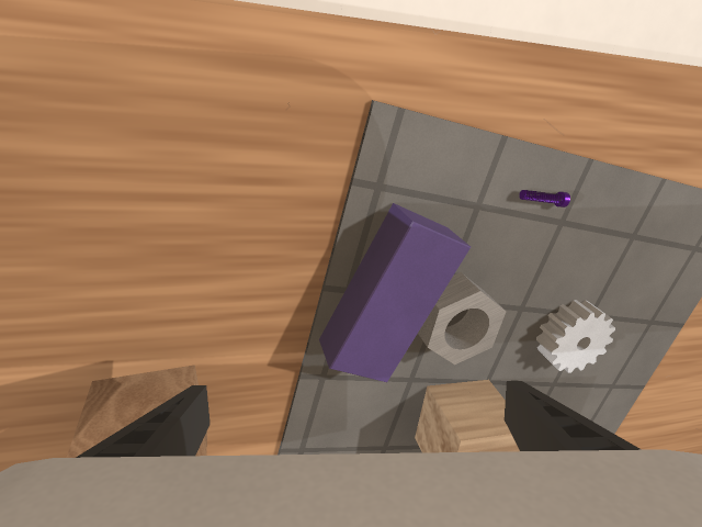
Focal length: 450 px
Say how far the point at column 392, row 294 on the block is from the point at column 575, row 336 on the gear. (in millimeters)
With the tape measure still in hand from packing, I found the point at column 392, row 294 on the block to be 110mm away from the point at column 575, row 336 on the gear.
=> 110mm
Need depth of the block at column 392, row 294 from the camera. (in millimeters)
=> Approx. 170mm
